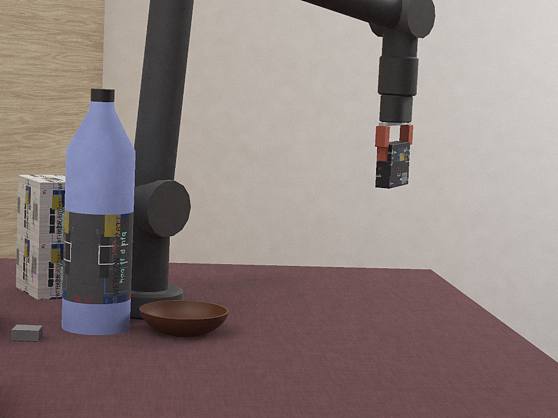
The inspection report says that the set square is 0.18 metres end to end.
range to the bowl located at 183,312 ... 1.55 metres
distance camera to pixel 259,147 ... 4.48 metres
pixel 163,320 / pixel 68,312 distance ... 0.13 metres
